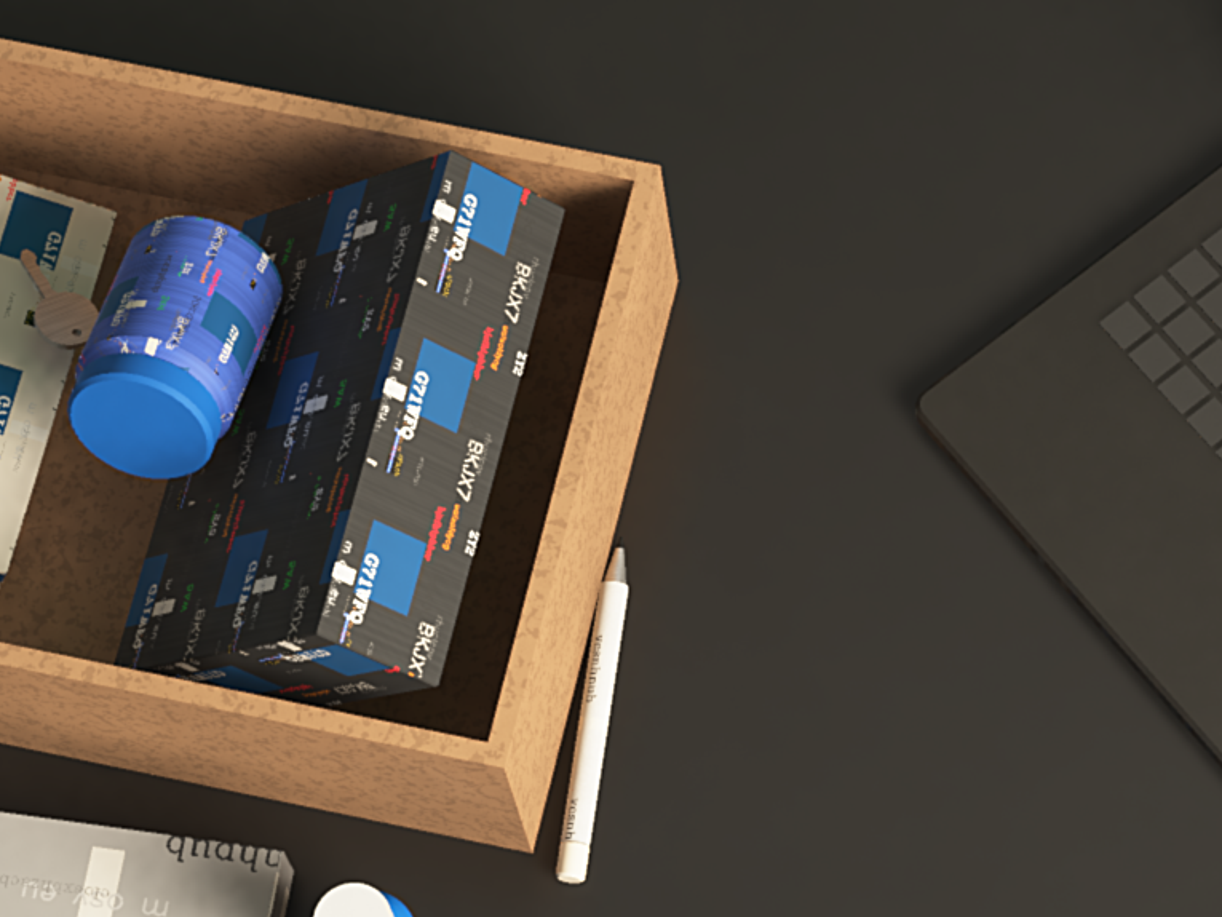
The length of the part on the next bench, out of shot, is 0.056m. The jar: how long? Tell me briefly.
I make the jar about 0.11m.
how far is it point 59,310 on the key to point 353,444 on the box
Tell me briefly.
approx 0.2m
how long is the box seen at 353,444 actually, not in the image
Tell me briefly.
I'd say 0.22m.
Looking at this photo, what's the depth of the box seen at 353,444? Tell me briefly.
It's about 1.76m away.
